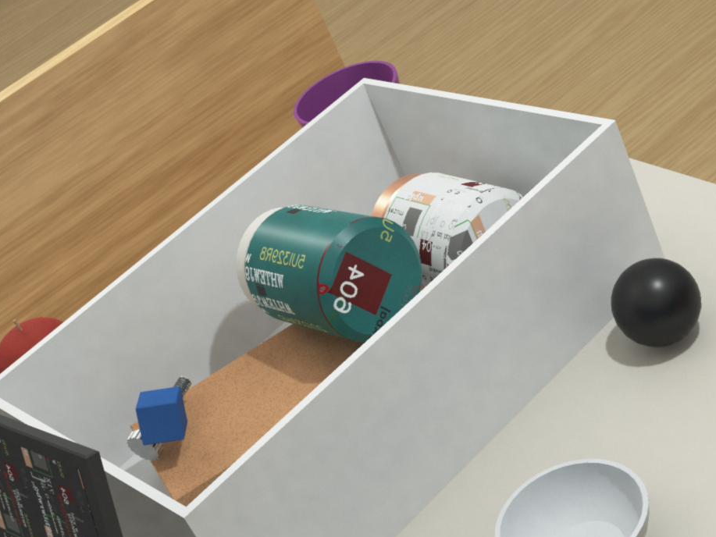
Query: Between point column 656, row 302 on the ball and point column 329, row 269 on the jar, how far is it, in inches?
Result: Approx. 8.1 inches
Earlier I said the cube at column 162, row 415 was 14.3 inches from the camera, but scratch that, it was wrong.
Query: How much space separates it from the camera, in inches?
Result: Approx. 38.7 inches
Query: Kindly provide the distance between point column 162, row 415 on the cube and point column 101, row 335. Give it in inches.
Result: Approx. 4.7 inches
